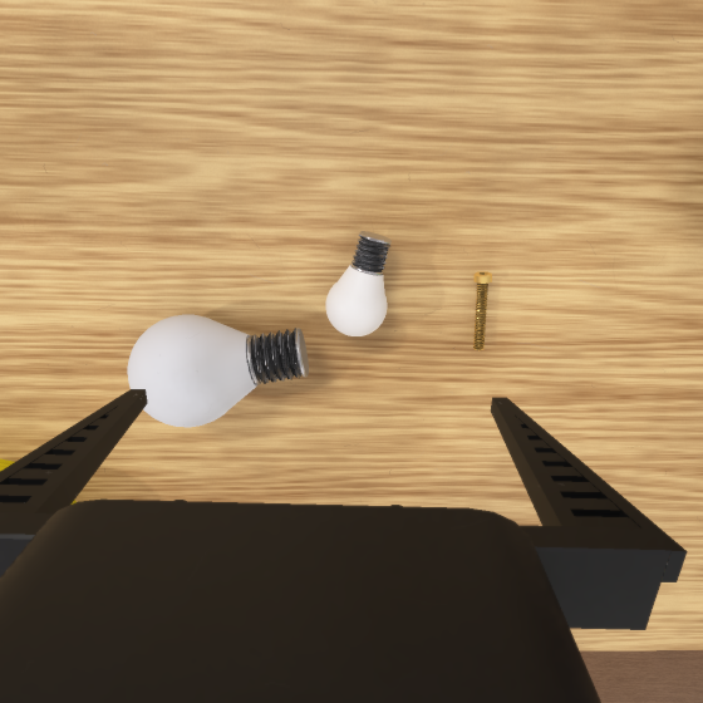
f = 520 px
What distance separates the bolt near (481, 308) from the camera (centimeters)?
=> 27.3 cm
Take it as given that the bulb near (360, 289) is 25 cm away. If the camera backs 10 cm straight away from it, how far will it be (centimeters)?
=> 35 cm
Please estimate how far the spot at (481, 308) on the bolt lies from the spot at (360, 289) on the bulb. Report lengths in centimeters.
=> 7 cm
